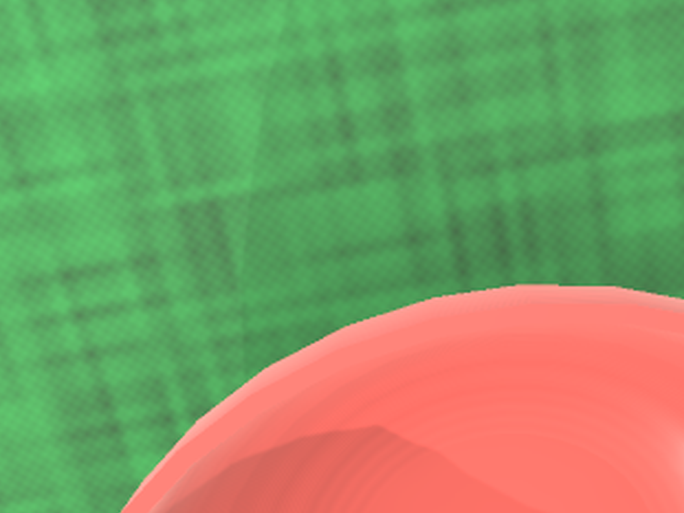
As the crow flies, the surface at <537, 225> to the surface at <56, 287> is 3.7 inches.
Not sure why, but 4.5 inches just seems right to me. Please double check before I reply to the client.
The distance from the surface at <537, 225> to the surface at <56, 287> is 3.7 inches.
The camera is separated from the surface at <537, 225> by 8.8 inches.
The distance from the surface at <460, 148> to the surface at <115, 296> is 2.9 inches.
